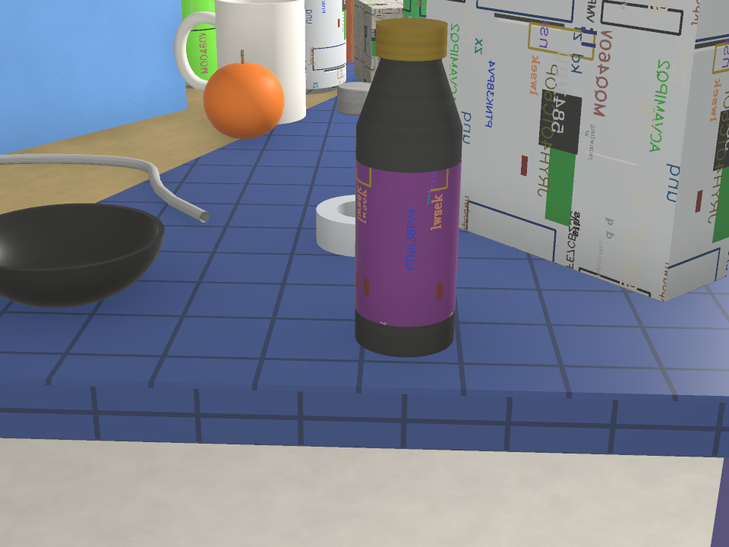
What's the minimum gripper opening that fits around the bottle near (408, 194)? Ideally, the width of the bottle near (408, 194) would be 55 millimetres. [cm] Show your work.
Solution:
Depth ≈ 46.4 cm
Opposite edges: (355, 186), (459, 189)
Apparent size = sqrt((459 - 355)^2 + (189 - 186)^2) = 104 px
Focal length ≈ 1080 px
Actual size = depth * apparent size / focal length = 46.4 * 104 / 1080 = 4.5 cm
